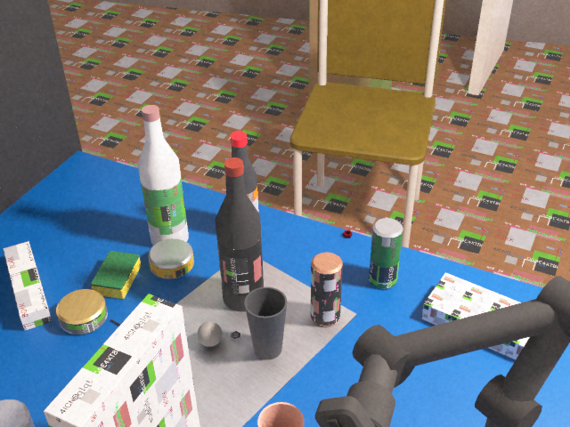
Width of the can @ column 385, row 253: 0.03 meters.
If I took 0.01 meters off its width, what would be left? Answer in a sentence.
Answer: Going by the figure you gave, it's 0.02 meters.
